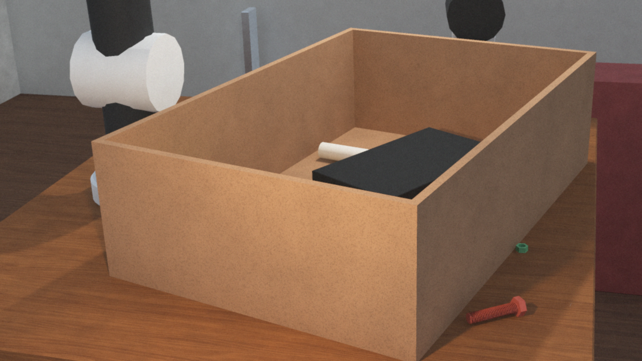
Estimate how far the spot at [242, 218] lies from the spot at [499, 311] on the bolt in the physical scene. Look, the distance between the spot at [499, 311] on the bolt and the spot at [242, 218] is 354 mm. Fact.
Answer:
354 mm.
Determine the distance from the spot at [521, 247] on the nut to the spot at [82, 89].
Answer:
About 755 mm.
